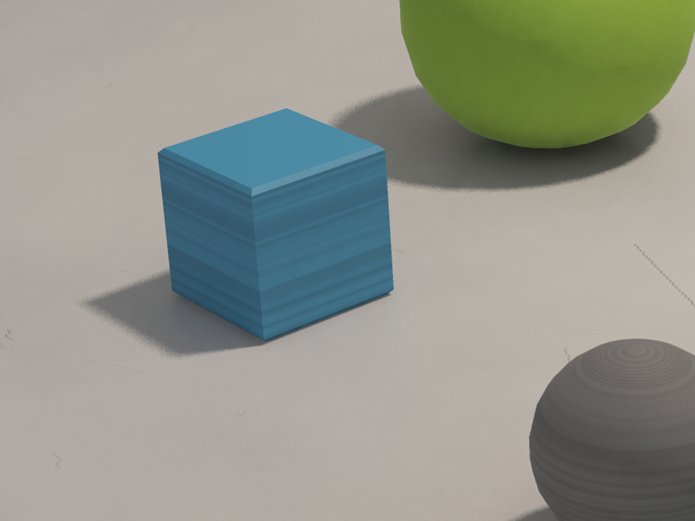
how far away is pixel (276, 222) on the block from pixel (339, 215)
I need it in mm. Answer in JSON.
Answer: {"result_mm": 19}
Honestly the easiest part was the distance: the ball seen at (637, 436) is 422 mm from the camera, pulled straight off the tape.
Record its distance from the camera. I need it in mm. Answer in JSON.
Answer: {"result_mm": 422}
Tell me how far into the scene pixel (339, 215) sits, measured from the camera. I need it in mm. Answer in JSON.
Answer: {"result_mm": 544}
